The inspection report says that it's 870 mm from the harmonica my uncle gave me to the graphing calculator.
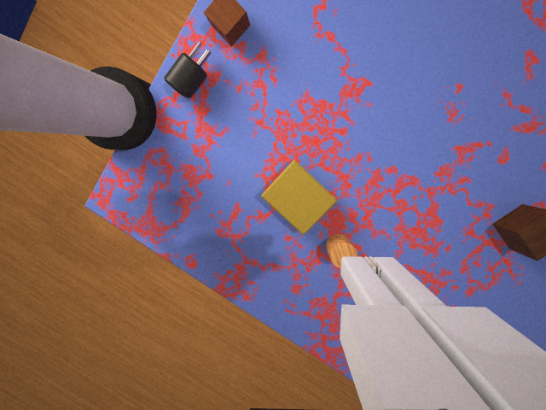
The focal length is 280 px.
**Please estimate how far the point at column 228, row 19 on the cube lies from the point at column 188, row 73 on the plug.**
66 mm

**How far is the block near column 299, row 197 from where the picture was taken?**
311 mm

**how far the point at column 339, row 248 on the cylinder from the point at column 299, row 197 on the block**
73 mm

